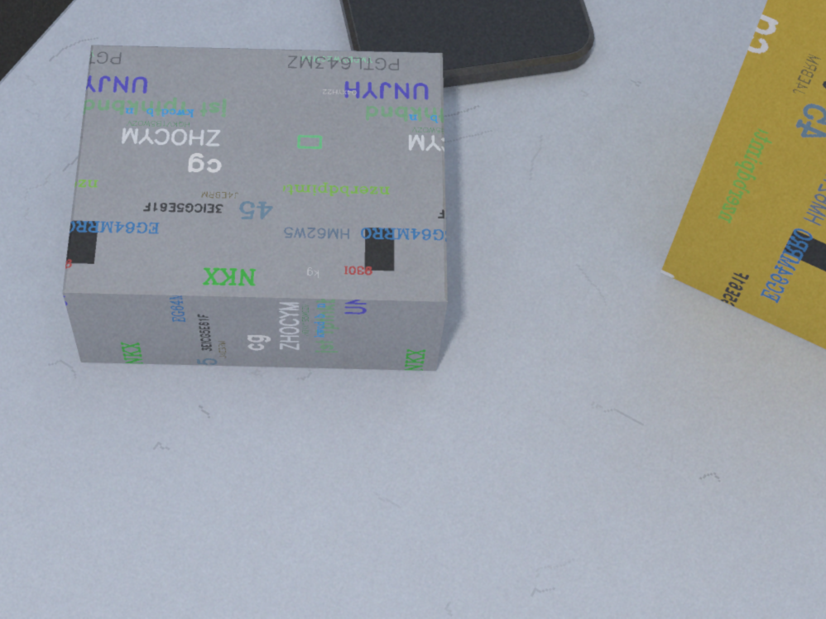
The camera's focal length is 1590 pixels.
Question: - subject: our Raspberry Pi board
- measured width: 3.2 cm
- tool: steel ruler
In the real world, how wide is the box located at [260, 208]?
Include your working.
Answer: Distance ≈ 43.4 cm
Edge pixels: (73, 203), (445, 212)
Apparent size = √((445 − 73)² + (212 − 203)²) = 372 px
Physical size = distance × apparent size ÷ focal length = 43.4 × 372 ÷ 1590 = 10.2 cm
